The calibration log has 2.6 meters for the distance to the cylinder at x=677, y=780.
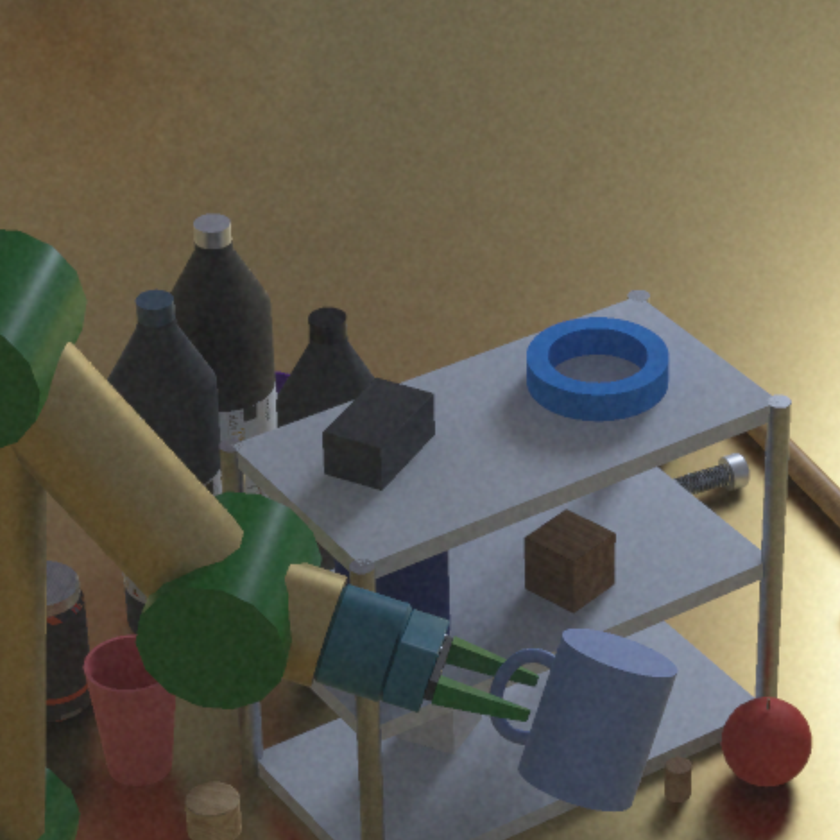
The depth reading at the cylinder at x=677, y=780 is 2.6 meters.
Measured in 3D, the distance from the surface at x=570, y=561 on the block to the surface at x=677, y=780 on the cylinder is 0.2 meters.
